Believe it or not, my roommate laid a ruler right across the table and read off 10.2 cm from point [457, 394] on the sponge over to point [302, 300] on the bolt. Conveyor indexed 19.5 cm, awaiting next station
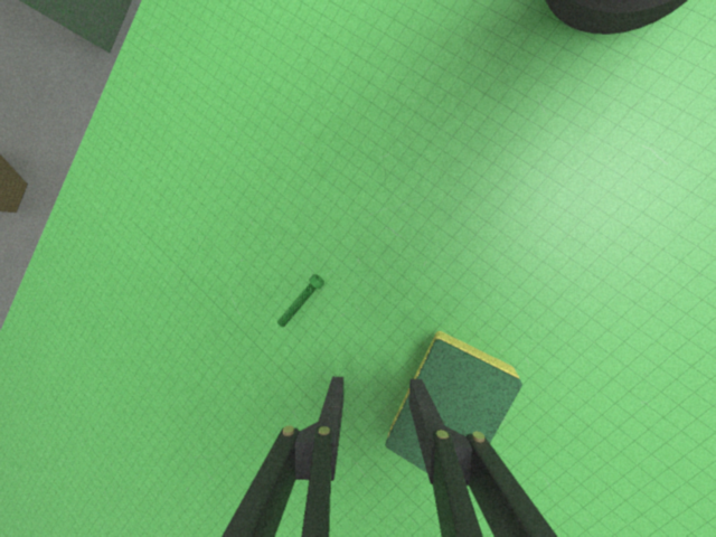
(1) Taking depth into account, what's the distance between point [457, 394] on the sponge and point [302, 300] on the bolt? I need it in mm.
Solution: 102 millimeters
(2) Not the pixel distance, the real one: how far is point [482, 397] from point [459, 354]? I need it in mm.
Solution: about 23 millimeters
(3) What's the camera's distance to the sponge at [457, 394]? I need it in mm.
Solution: about 146 millimeters
